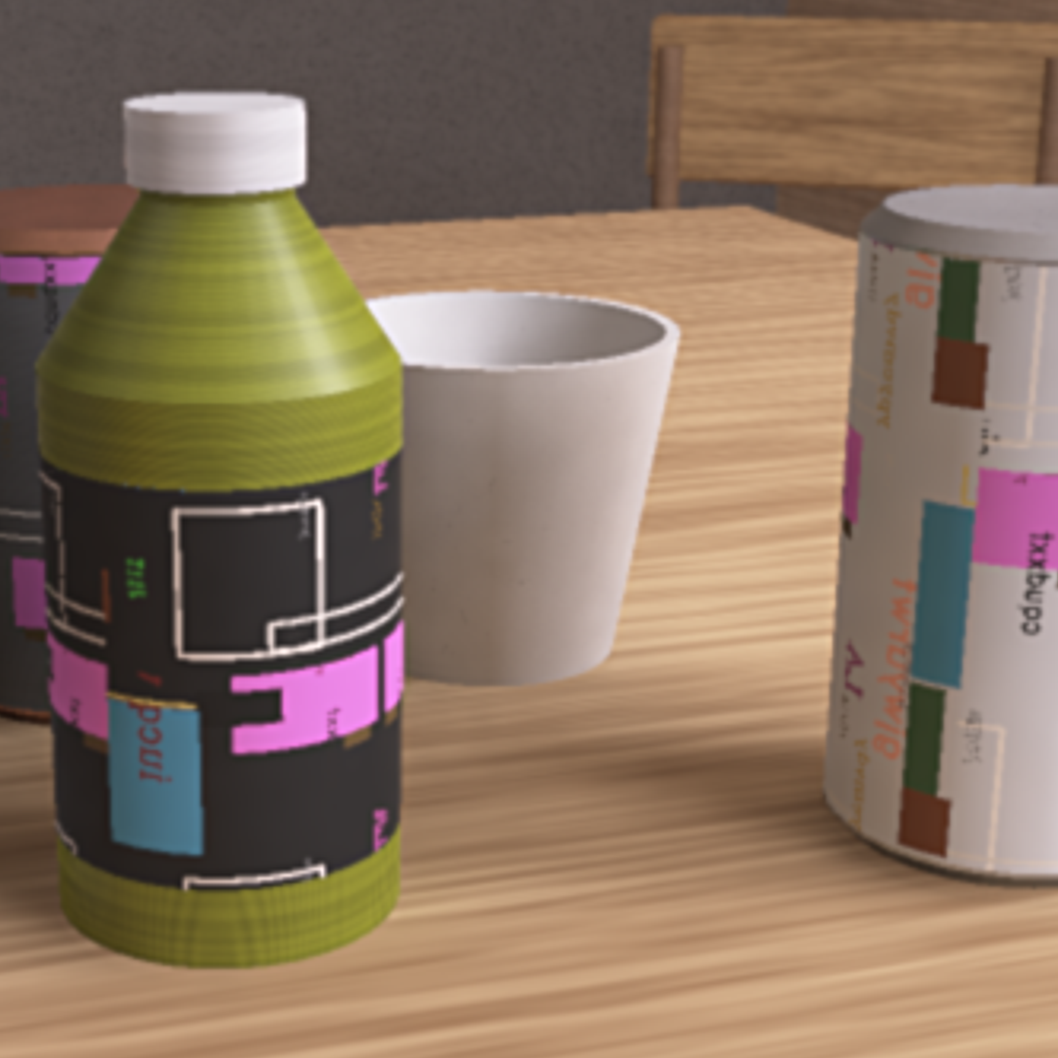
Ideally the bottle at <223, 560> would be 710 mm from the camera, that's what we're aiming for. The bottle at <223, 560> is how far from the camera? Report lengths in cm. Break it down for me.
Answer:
Actual size ~ 14.8 cm
Edges: (219, 93), (219, 967)
Size in pixels = 967 - 93 = 874 px
Focal length ~ 2180 px
Depth = focal length * actual size / size in pixels = 2180 * 14.8 / 874 = 36.9 cm
